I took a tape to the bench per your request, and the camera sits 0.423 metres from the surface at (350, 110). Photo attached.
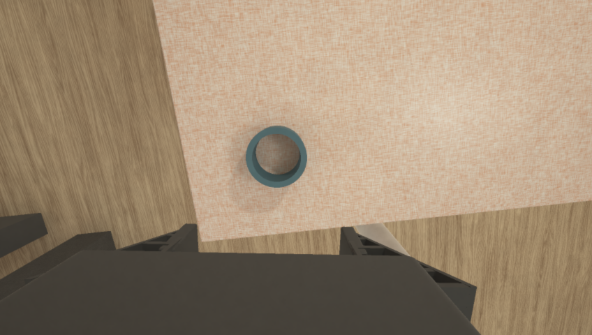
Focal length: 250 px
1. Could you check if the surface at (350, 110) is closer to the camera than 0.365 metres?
Nope.
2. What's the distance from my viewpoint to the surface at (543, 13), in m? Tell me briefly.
Depth: 0.399 metres.
